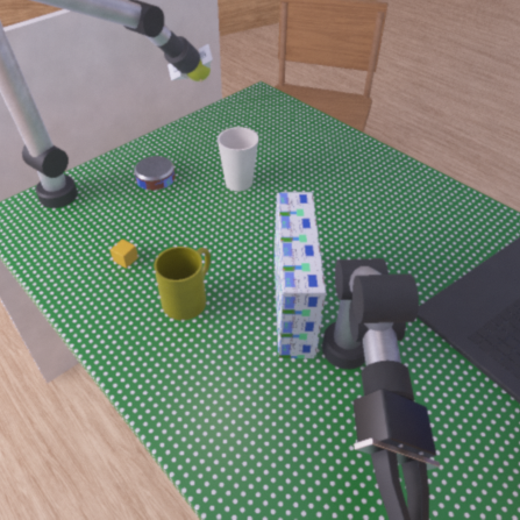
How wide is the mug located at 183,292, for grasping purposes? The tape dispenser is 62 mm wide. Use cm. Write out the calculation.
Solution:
Distance from the camera ≈ 80.6 cm
Edge pixels: (157, 283), (204, 283)
Size in the image = 204 - 157 = 47 px
Focal length ≈ 510 px
Physical size = distance from the camera × size in the image / focal length = 80.6 × 47 / 510 = 7.4 cm
